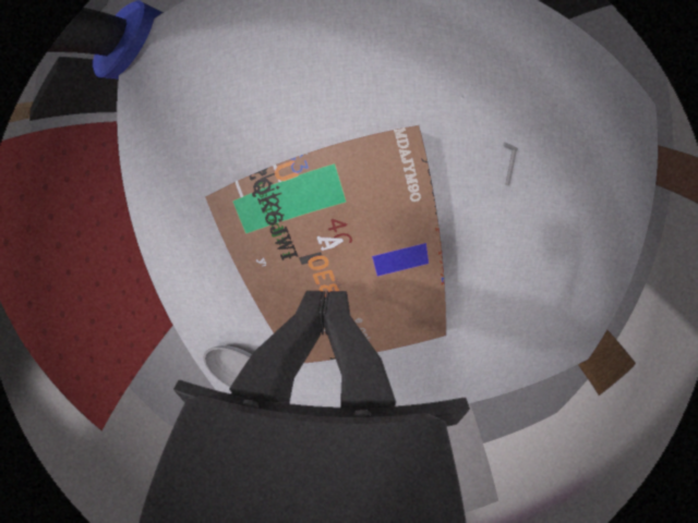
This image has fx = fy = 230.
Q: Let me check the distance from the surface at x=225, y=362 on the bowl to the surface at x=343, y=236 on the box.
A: The distance is about 225mm.
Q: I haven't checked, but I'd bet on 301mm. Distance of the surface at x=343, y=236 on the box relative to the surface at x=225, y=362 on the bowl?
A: ~225mm
